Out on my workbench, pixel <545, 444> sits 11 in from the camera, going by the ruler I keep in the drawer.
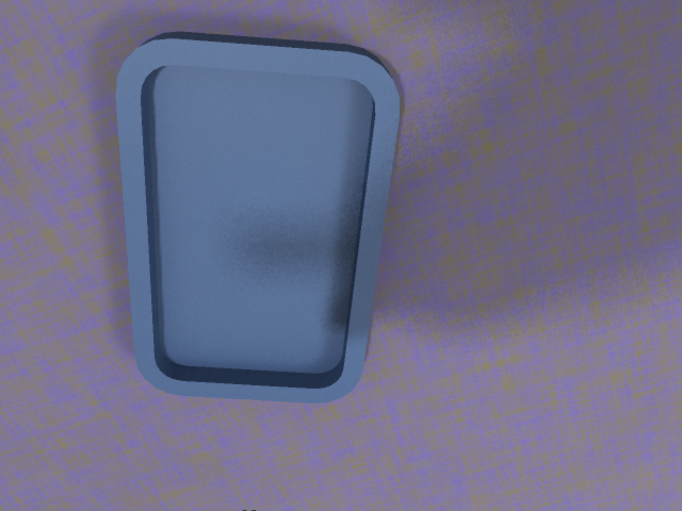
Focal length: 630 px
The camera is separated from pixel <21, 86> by 8 in.
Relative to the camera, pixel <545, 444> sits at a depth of 11 in.
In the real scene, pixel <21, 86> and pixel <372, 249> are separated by 5 in, point to point.
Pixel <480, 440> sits 11 in from the camera.
